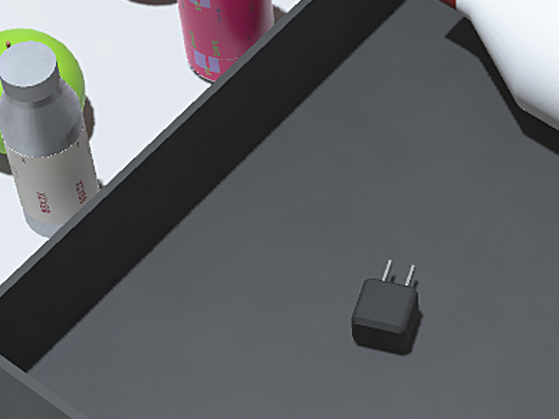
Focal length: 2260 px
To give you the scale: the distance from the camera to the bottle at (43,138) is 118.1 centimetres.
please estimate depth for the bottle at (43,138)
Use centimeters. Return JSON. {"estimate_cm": 118.1}
